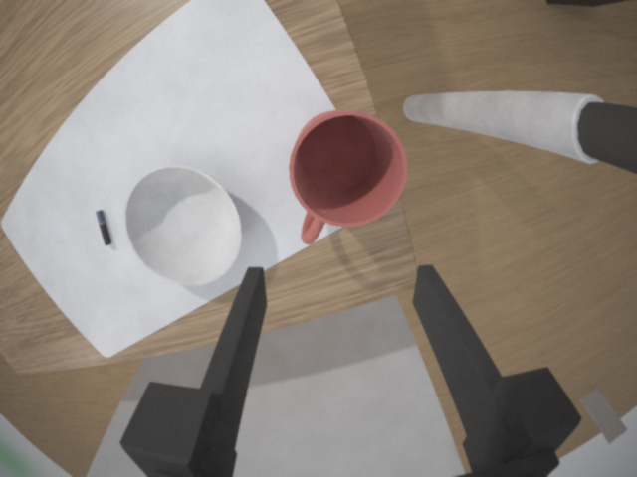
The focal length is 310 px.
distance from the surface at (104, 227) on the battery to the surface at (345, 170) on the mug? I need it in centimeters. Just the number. 29
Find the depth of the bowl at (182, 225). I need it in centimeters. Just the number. 32.2
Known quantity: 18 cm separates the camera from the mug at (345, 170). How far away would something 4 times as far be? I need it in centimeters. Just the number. 72
